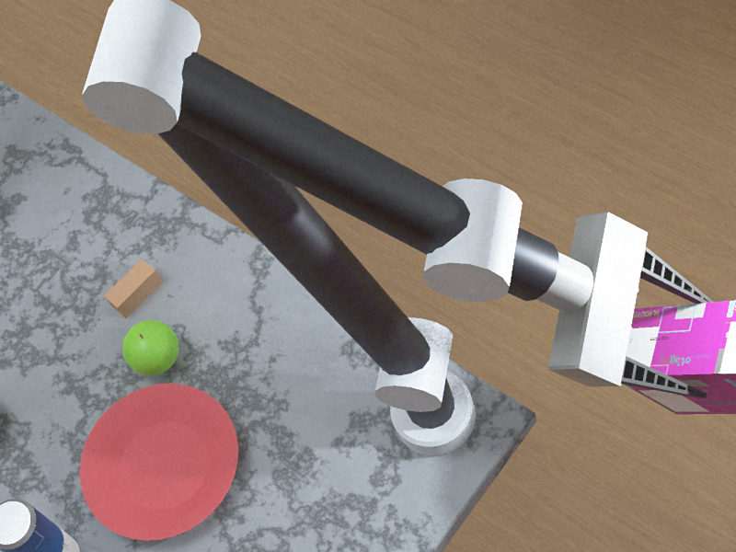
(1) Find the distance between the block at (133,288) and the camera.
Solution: 1.68 m
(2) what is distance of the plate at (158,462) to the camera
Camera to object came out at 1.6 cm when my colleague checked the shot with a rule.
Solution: It looks closer to 1.6 m, so I'd double-check that 1.6 cm.
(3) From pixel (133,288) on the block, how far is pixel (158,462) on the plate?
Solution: 0.21 m
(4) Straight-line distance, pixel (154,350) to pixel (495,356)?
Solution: 1.06 m
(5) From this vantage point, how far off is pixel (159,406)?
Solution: 1.62 m
